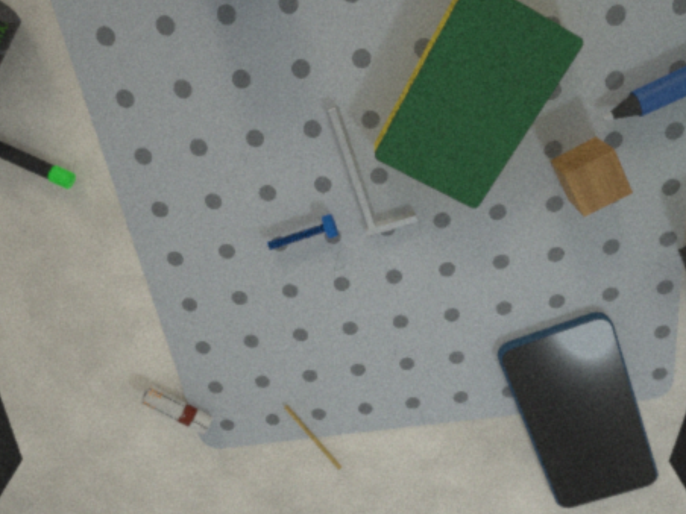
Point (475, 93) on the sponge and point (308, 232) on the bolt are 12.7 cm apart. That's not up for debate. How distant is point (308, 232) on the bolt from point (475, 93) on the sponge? No need to estimate: it's 12.7 cm.
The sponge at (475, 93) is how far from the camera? That's 31.9 cm.
